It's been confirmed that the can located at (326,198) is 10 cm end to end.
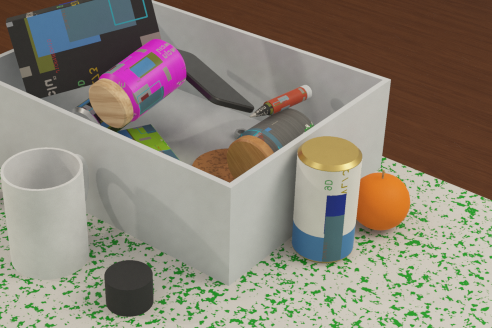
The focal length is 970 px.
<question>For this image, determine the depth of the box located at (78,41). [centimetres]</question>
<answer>86.2 cm</answer>
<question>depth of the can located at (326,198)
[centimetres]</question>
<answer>73.7 cm</answer>
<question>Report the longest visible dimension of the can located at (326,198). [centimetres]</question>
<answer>10 cm</answer>
